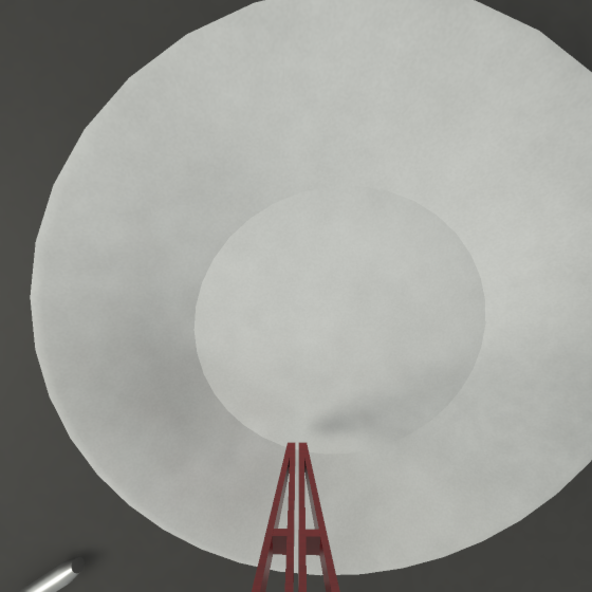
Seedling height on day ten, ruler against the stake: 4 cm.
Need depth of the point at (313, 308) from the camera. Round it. 10 cm.
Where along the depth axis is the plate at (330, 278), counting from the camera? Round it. 10 cm.
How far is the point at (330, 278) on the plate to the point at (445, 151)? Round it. 5 cm.
